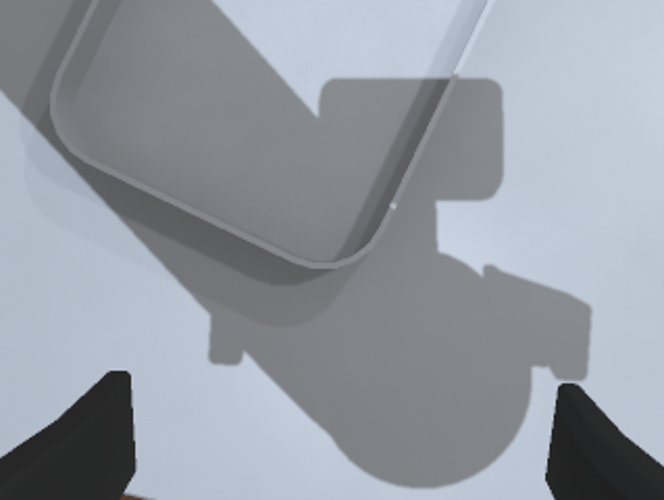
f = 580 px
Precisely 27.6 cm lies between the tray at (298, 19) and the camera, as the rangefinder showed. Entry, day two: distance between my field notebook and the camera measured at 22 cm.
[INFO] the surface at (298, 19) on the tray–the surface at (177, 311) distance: 15.2 cm
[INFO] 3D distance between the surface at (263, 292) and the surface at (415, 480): 11.6 cm
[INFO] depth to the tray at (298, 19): 27.6 cm
